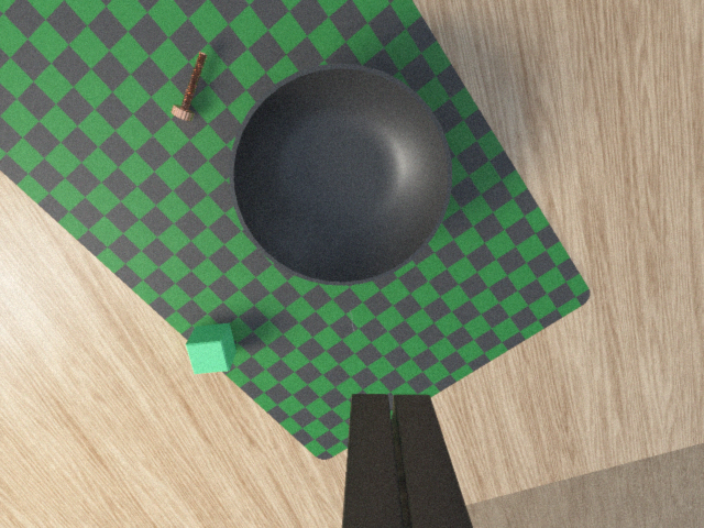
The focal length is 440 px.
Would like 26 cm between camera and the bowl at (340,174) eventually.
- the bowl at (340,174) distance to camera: 33.1 cm
